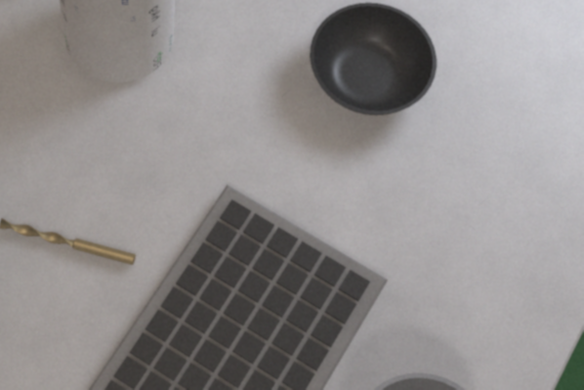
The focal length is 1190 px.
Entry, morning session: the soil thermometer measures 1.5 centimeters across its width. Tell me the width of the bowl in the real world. 9.2 centimeters
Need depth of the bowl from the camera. 89.7 centimeters
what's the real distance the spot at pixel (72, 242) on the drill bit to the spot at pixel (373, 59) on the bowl 26.7 centimeters
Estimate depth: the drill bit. 83.1 centimeters
